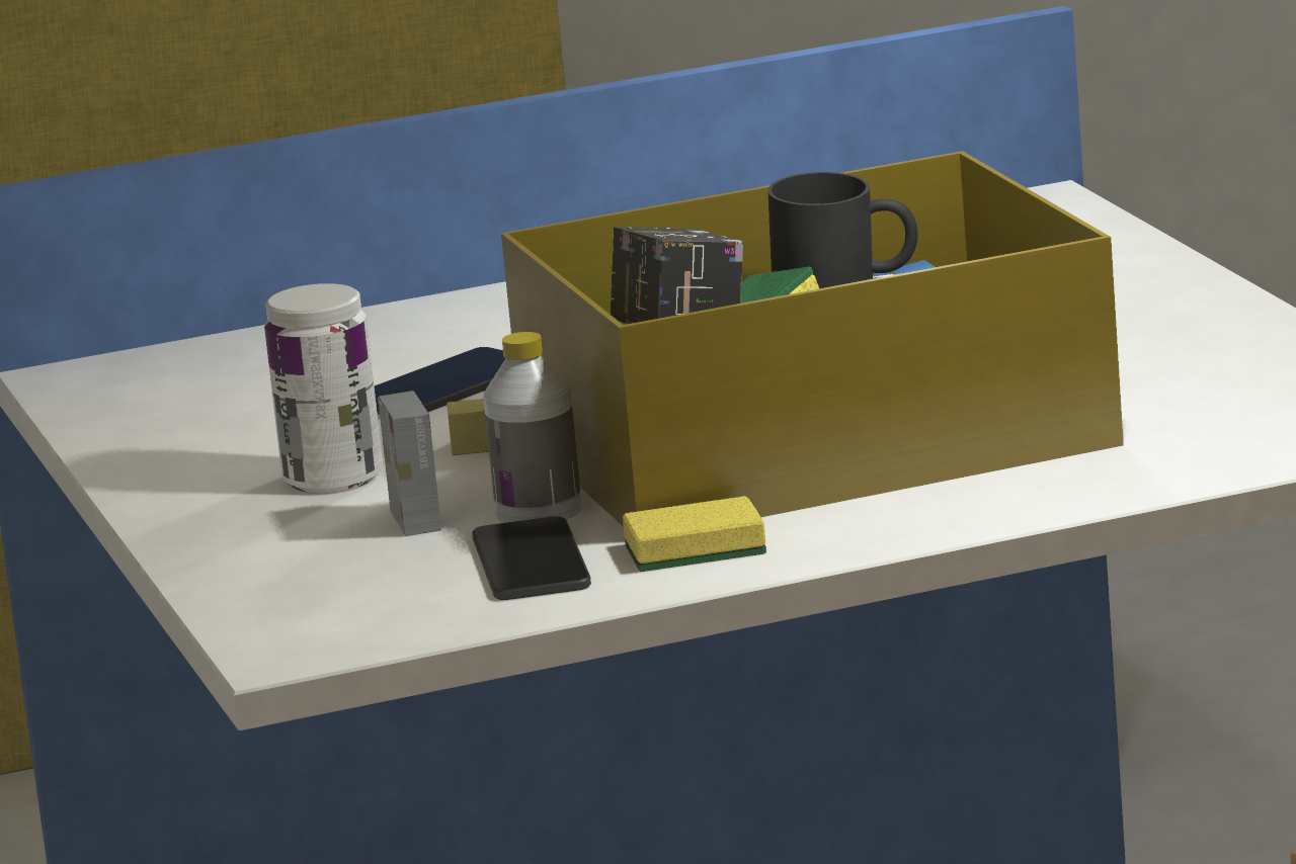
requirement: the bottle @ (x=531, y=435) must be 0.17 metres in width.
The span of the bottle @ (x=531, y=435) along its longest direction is 0.14 metres.
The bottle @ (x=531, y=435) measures 0.07 metres across.
